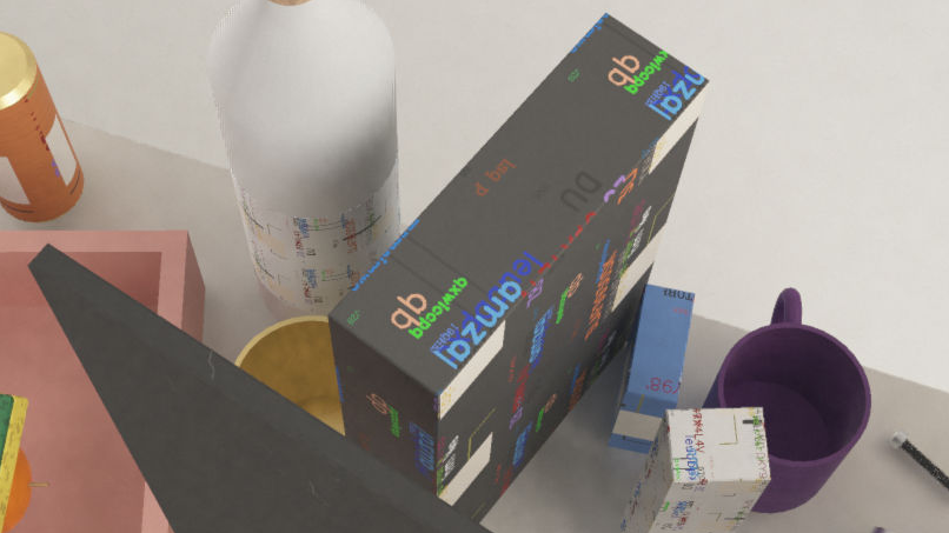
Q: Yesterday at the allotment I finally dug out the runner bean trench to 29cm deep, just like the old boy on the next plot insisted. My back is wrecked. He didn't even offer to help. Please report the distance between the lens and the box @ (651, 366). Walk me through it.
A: Actual size ≈ 3.1 cm
Edges: (623, 364), (680, 375)
Apparent size = sqrt((680 - 623)^2 + (375 - 364)^2) = 58 px
Focal length ≈ 1500 px
Distance from the camera = focal length * actual size / apparent size = 1500 * 3.1 / 58 = 80.2 cm
